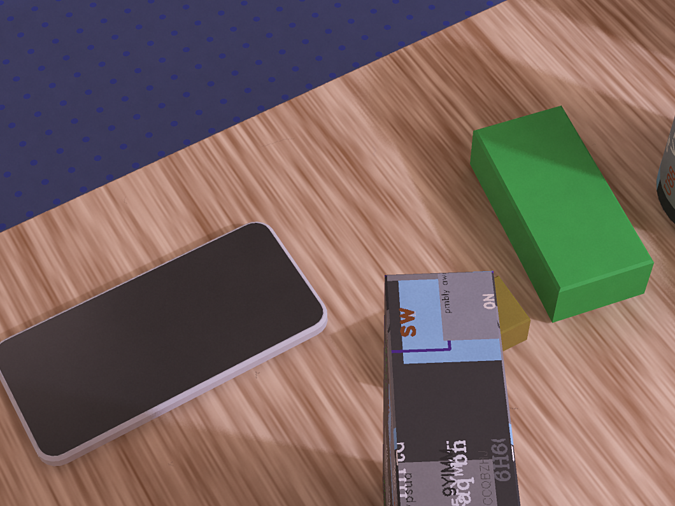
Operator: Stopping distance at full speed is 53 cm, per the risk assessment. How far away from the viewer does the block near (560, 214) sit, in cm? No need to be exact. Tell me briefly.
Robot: Approximately 62 cm.
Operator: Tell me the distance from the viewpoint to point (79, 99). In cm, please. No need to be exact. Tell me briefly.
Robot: Point (79, 99) sits about 152 cm away.
